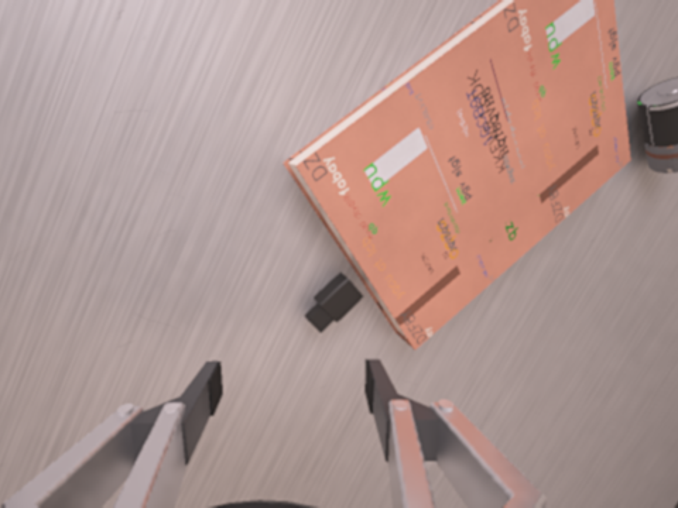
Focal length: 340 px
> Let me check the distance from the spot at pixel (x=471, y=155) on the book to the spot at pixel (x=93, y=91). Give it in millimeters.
178 mm
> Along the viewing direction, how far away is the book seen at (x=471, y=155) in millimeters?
189 mm
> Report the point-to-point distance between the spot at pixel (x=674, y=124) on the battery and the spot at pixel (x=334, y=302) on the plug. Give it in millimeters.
272 mm
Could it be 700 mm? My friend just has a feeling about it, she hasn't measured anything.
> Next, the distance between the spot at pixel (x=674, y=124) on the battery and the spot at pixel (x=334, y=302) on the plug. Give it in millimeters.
272 mm
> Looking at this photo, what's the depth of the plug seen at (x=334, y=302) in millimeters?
192 mm
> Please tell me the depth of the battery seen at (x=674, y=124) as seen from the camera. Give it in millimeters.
253 mm
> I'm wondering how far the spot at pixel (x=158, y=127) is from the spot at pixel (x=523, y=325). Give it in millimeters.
300 mm
